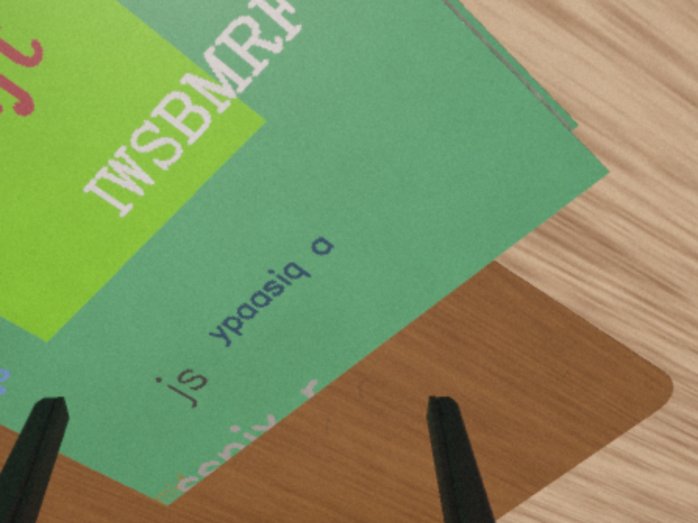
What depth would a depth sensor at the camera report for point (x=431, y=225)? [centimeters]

16.3 cm.

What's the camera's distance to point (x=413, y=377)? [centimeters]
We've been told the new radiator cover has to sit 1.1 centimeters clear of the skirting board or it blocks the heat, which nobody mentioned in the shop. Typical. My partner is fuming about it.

22.1 cm.

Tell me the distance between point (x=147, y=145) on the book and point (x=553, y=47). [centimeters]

8.7 cm.

